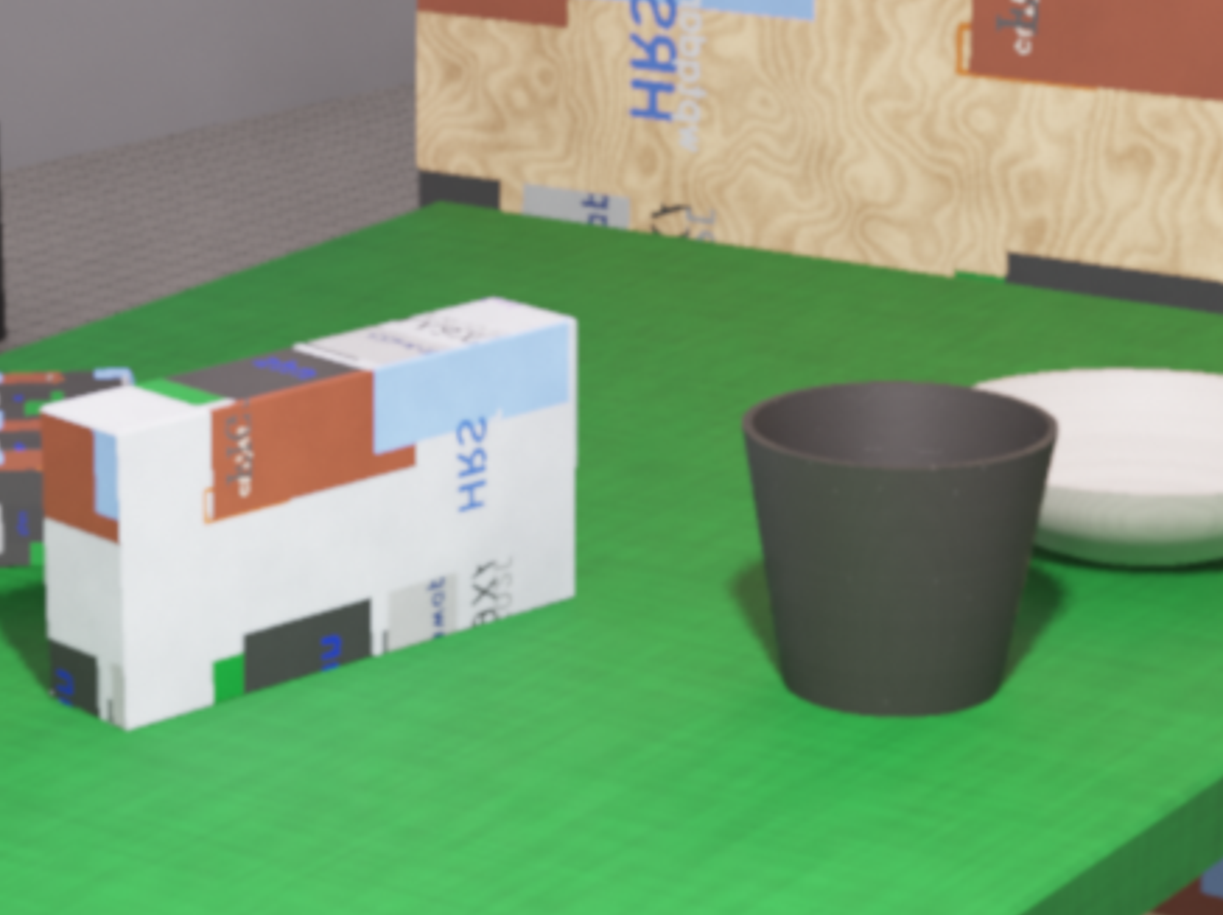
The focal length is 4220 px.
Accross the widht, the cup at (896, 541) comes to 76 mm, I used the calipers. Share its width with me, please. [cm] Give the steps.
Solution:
Real size = 7.6 cm (from the question)
There's nothing to calculate: the width is 7.6 cm.
